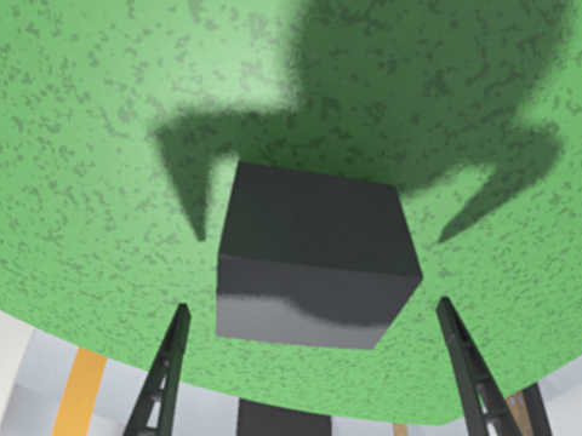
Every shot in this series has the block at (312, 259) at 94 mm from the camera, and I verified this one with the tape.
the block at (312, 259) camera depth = 94 mm.
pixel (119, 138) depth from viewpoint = 114 mm.
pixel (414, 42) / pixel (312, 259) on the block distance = 68 mm.
